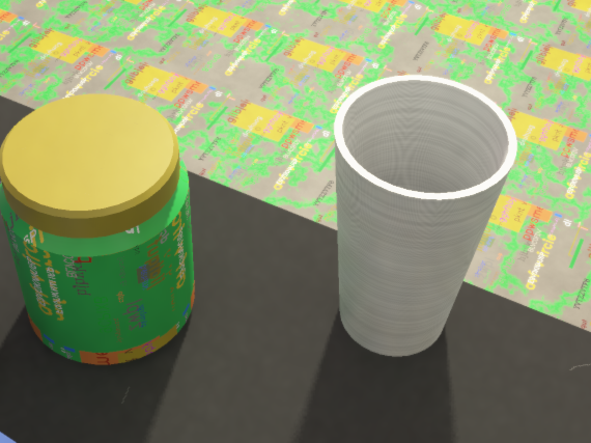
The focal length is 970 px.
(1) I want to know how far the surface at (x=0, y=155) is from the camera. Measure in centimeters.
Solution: 36.9 cm
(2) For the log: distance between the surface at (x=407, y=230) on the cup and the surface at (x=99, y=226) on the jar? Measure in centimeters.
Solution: 11.4 cm
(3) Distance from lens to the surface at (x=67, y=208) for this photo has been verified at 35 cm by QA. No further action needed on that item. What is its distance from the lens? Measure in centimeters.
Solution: 35 cm
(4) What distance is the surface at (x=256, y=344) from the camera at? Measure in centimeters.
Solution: 43.1 cm
